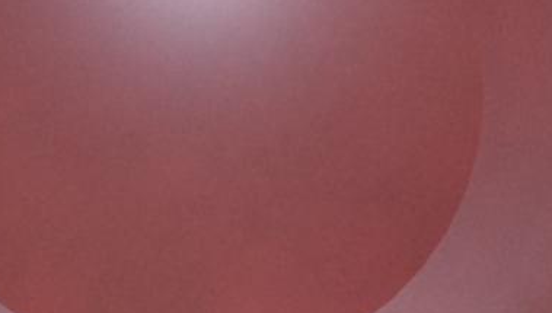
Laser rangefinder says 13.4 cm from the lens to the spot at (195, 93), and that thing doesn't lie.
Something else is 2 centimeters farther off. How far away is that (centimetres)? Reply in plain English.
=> It works out to 15.4 centimeters.
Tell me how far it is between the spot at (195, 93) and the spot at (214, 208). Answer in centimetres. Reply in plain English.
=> Going straight from the spot at (195, 93) to the spot at (214, 208) covers 2.4 centimeters.
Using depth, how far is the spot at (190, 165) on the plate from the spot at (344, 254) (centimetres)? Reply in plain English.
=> Between the spot at (190, 165) on the plate and the spot at (344, 254), the distance is 3.8 centimeters.
